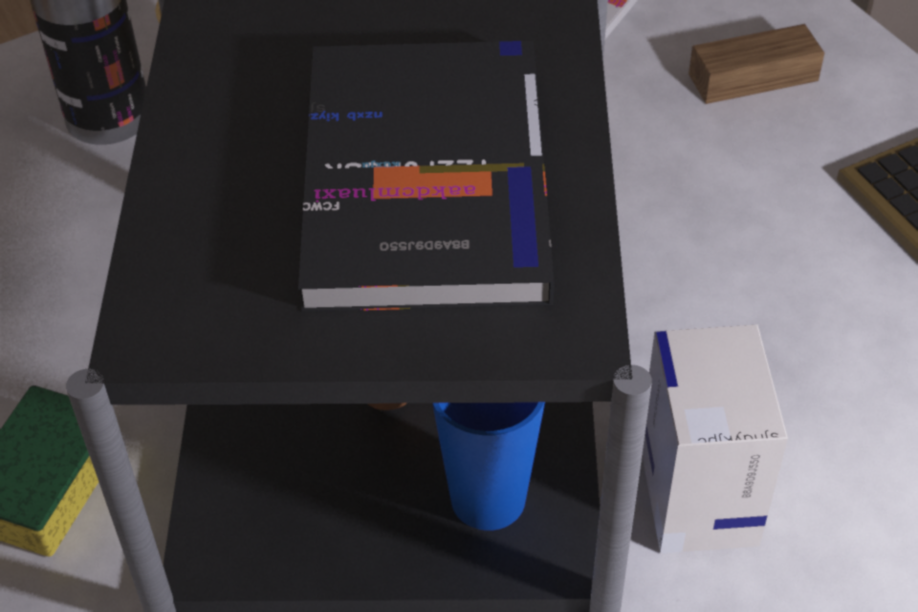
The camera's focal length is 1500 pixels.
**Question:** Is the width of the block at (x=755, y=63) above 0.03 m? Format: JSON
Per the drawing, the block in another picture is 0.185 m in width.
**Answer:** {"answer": true}

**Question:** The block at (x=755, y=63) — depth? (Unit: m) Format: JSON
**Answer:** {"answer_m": 1.187}

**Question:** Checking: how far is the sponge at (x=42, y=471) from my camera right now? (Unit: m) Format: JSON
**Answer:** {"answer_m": 0.936}

